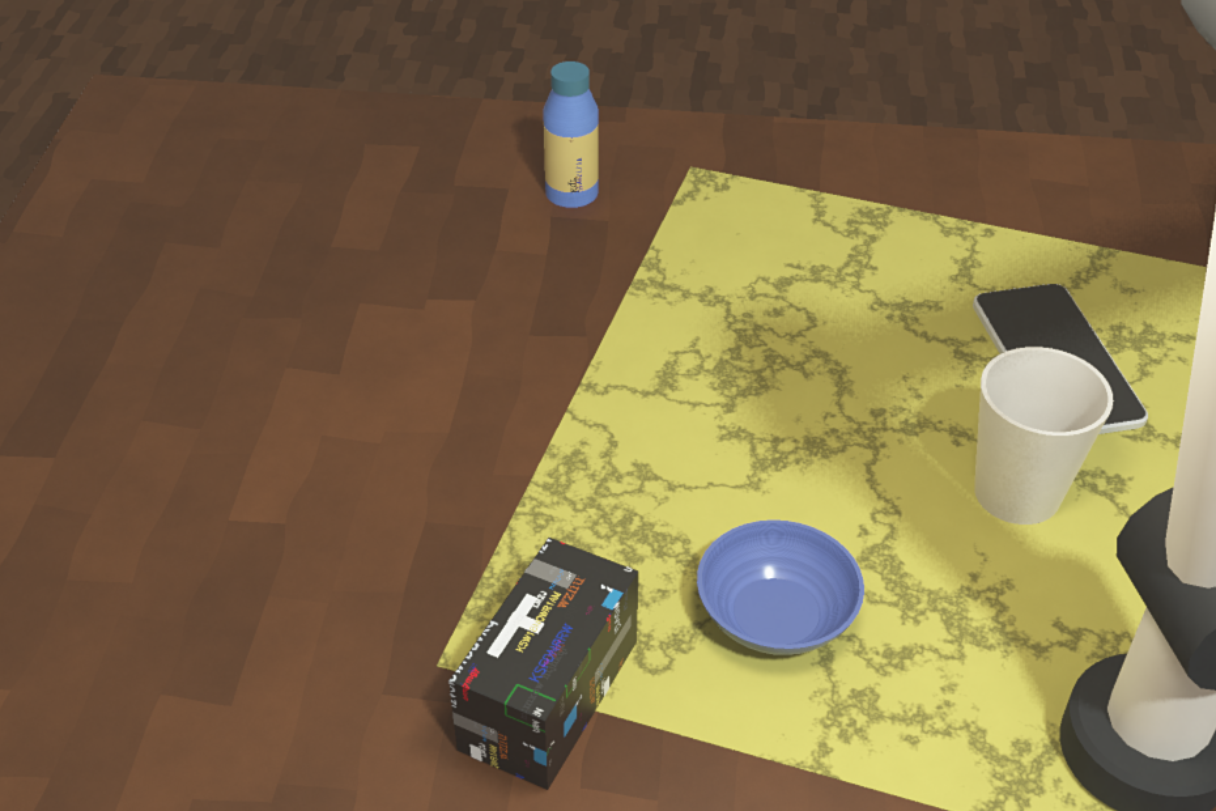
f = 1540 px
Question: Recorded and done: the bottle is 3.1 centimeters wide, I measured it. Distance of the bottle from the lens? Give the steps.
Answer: Actual span ~ 3.1 cm (from the question)
Edges: (544, 134), (596, 134)
Apparent span = 596 - 544 = 52 px
Depth = focal length * actual span / apparent span = 1540 * 3.1 / 52 = 91.8 cm
